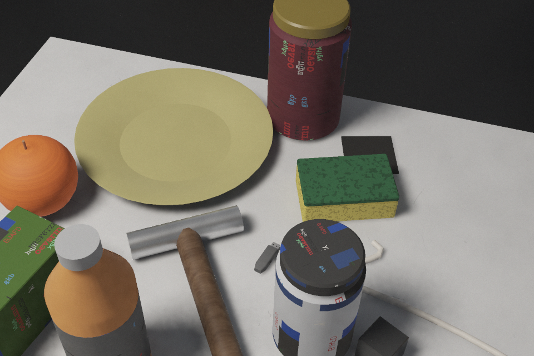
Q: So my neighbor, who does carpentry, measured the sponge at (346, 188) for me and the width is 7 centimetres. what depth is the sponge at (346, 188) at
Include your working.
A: Physical size = 7.0 cm (as stated)
Opposite edges: (345, 156), (349, 220)
Size in the image = sqrt((349 - 345)^2 + (220 - 156)^2) = 64 px
Focal length ≈ 700 px
Depth = focal length * physical size / size in the image = 700 * 7.0 / 64 = 76.6 cm
